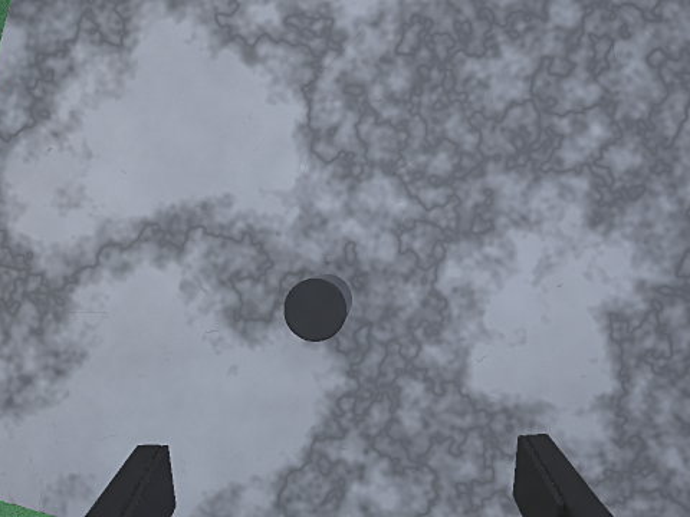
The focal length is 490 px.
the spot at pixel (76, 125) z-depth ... 30.6 centimetres
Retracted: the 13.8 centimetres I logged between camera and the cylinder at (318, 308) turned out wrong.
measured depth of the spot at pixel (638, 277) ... 28.4 centimetres
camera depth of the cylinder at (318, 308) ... 24.1 centimetres
